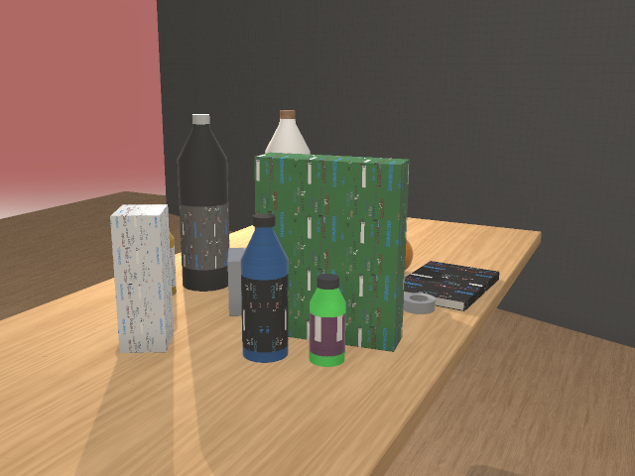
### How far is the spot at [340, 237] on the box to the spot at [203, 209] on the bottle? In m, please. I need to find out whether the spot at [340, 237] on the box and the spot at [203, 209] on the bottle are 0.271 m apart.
0.33

